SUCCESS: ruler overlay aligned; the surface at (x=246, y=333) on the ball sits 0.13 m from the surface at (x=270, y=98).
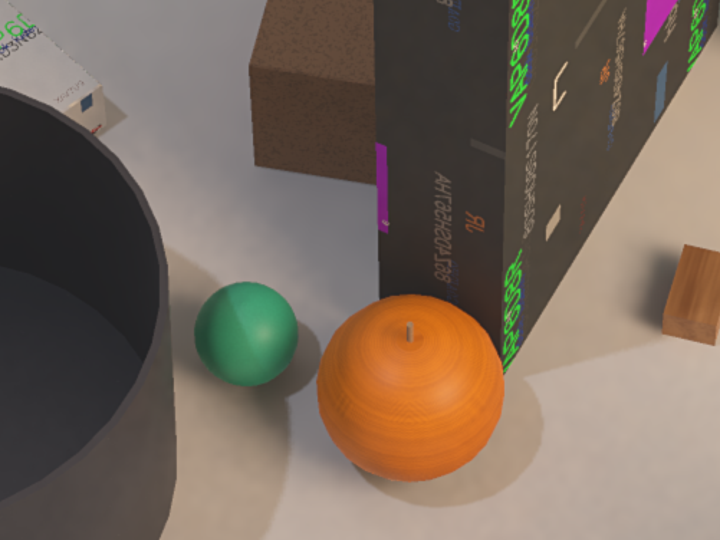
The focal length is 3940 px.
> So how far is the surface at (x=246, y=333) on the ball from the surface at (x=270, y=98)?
It comes to 0.13 m.
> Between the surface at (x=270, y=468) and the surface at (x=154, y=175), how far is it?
It comes to 0.18 m.
